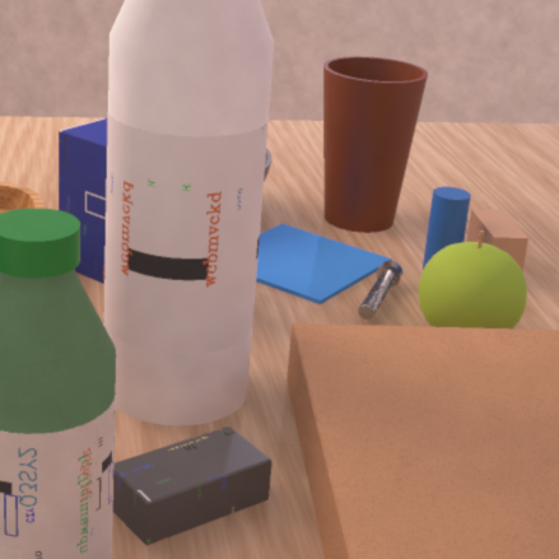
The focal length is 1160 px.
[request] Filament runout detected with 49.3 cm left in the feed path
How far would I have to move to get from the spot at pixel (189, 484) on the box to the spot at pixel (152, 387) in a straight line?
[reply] approximately 8.7 cm
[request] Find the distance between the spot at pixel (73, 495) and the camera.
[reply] approximately 40.1 cm
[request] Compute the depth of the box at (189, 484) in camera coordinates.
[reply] approximately 49.2 cm
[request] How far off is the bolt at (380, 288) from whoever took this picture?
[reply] approximately 71.5 cm
